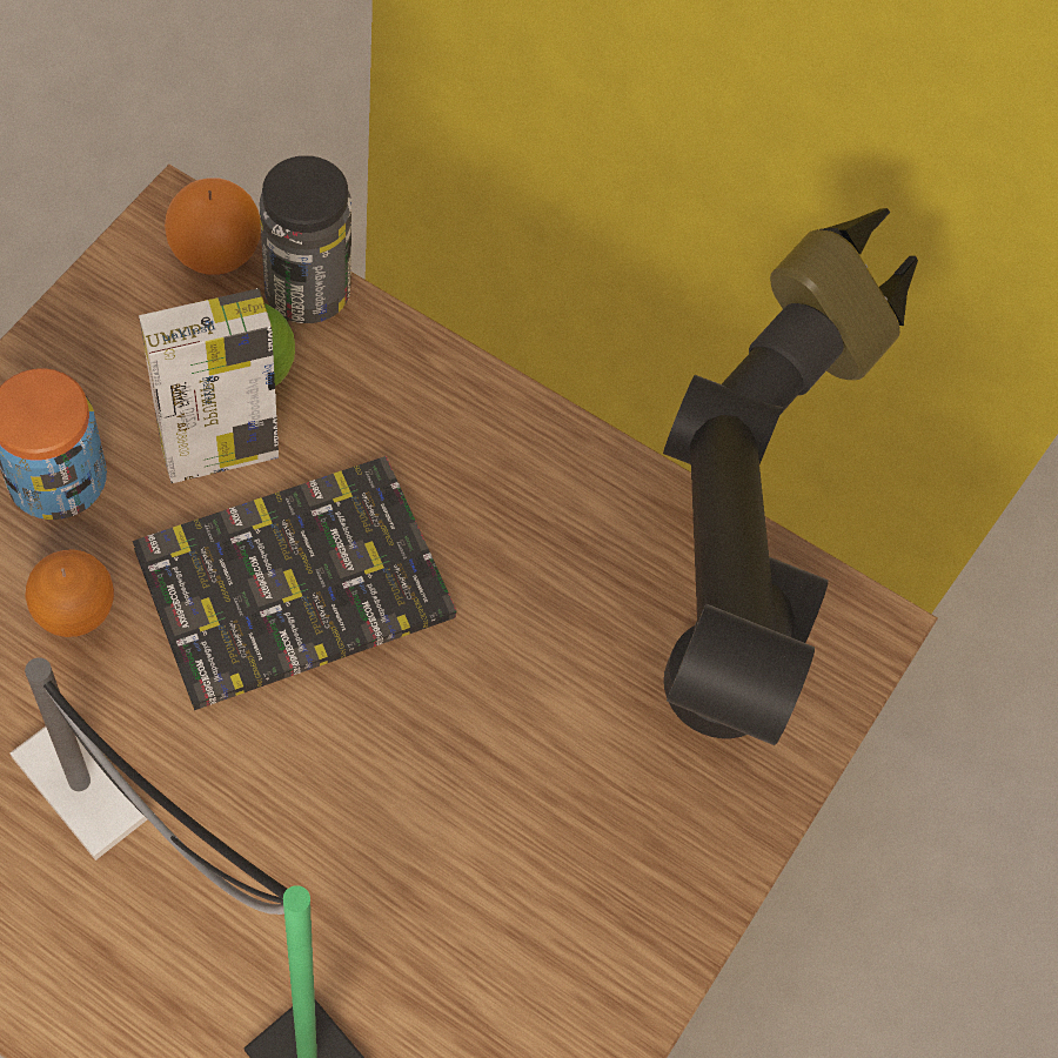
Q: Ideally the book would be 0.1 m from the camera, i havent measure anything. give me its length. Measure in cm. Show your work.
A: Depth ≈ 141.7 cm
Endpoints: (162, 626), (421, 534)
Apparent size = √((421 - 162)² + (626 - 534)²) = 275 px
Focal length ≈ 1810 px
Actual size = depth · apparent size / focal length = 141.7 · 275 / 1810 = 21.5 cm
